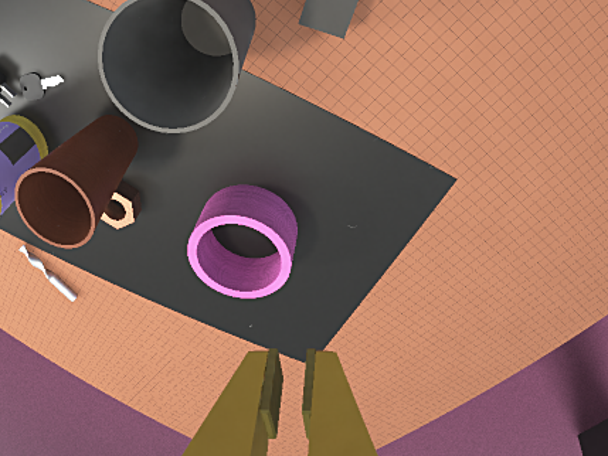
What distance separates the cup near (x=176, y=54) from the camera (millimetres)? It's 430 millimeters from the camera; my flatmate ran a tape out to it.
It's 430 millimeters away.
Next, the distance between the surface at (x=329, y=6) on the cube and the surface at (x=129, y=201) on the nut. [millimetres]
Straight line: 302 millimeters.
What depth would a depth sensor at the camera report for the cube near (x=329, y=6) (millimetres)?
That's 388 millimeters.
